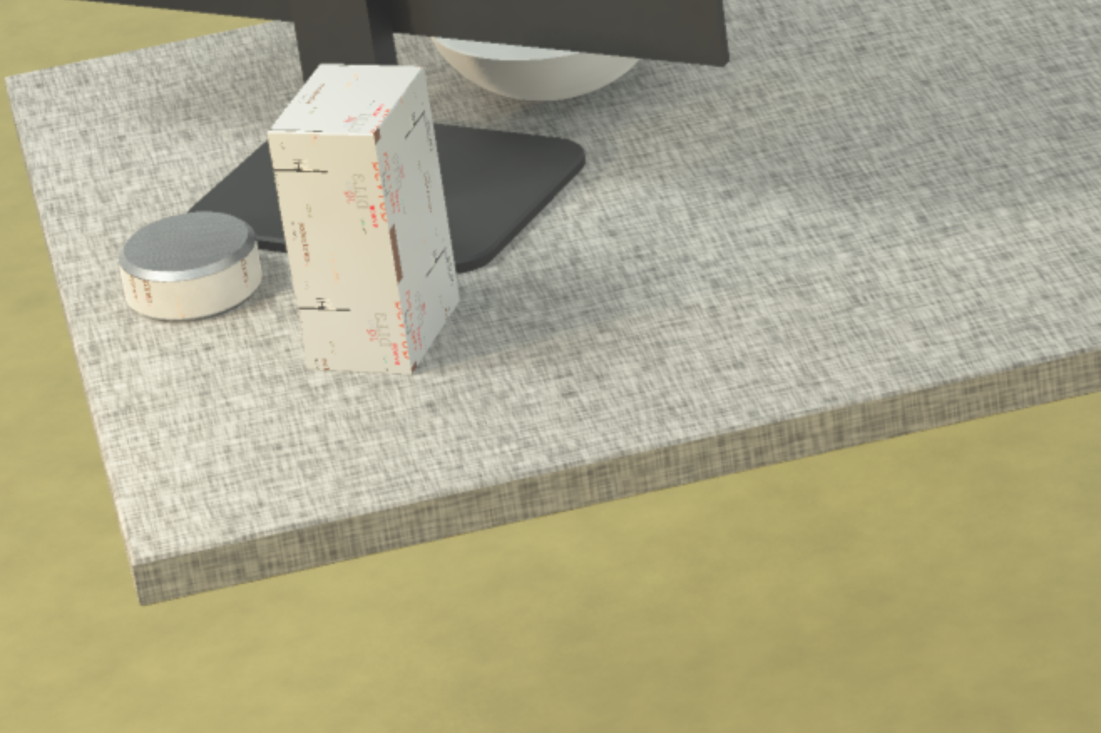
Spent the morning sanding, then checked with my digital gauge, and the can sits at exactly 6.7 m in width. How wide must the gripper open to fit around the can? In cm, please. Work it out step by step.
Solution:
6.7 m can't be right, so I'll go by the picture.
Distance from the camera ~ 256.8 cm
Opposite edges: (123, 279), (258, 254)
Span in the image = sqrt((258 - 123)**2 + (279 - 254)**2) = 137 px
Focal length ~ 4240 px
Physical span = distance from the camera * span in the image / focal length = 256.8 * 137 / 4240 = 8.3 cm
